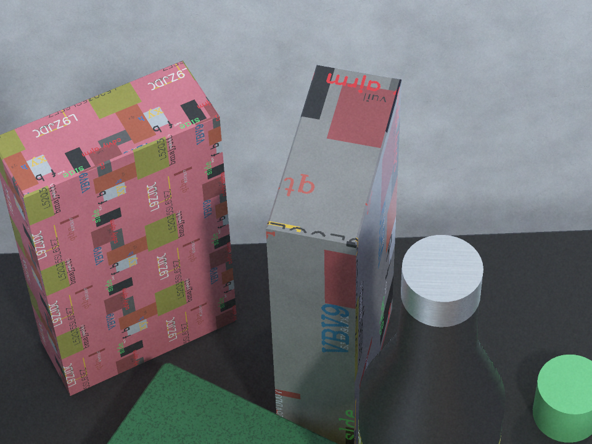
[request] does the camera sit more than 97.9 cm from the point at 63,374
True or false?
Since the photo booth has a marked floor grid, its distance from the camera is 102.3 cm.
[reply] True.
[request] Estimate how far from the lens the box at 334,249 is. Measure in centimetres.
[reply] Approximately 84.5 cm.
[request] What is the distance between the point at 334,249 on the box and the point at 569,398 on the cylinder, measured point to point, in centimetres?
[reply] Approximately 21.3 cm.
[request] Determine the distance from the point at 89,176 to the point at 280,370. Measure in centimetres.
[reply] Approximately 14.6 cm.
